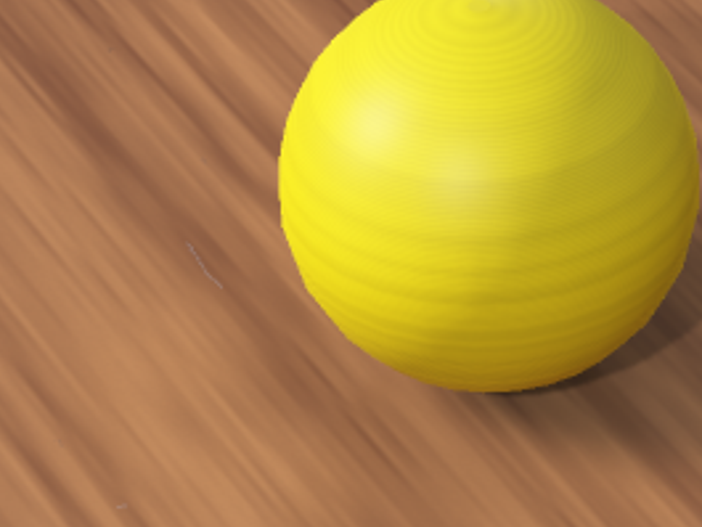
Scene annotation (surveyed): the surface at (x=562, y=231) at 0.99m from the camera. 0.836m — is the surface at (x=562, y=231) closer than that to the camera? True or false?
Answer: false
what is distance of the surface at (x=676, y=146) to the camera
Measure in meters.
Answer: 1.009m
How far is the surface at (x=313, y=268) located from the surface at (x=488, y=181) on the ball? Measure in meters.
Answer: 0.049m
